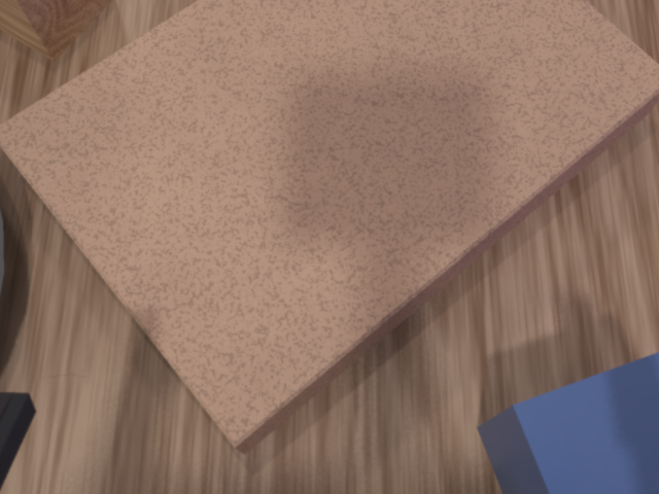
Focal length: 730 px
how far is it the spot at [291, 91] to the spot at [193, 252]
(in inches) It's about 1.9 in.
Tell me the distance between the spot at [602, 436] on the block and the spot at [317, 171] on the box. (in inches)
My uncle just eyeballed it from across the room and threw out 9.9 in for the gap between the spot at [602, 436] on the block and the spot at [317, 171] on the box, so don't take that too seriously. About 3.4 in.
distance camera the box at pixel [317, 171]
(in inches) Roughly 7 in.
